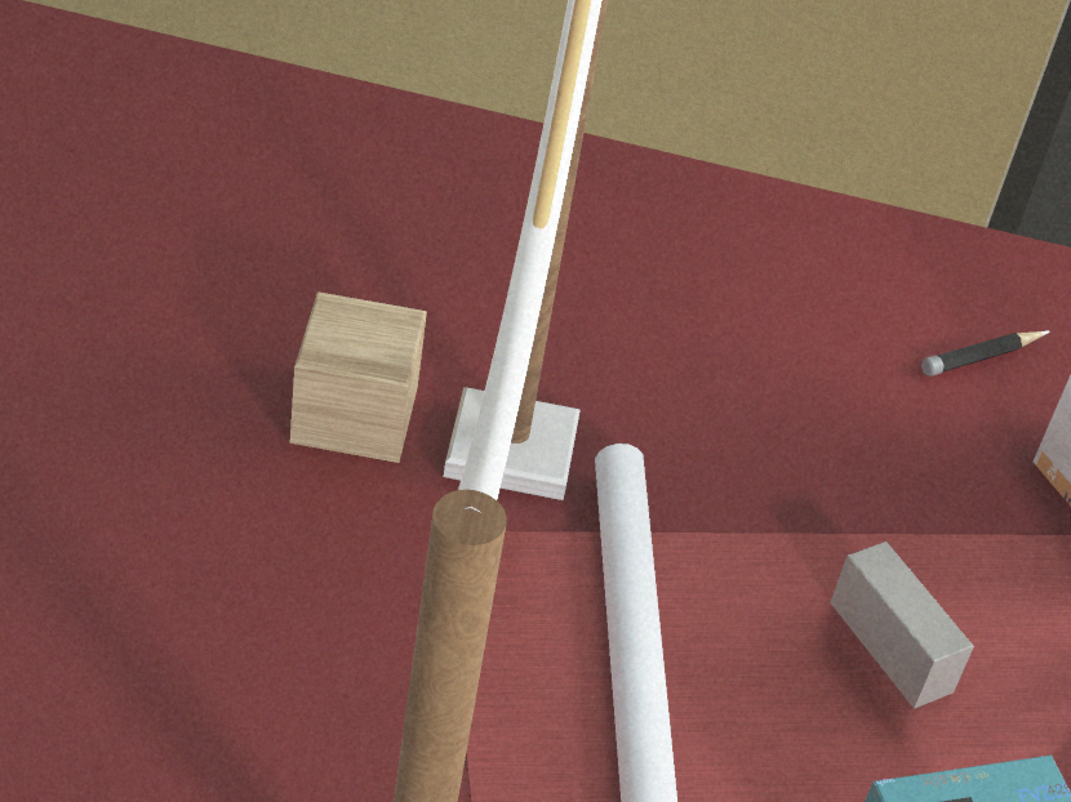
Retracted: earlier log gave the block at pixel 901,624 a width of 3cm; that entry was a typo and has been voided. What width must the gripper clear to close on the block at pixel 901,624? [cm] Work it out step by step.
Distance ≈ 97.2 cm
Edge pixels: (868, 649), (932, 598)
Span in pixels = sqrt((932 - 868)^2 + (649 - 598)^2) = 82 px
Focal length ≈ 2060 px
Real span = distance * span in pixels / focal length = 97.2 * 82 / 2060 = 3.9 cm
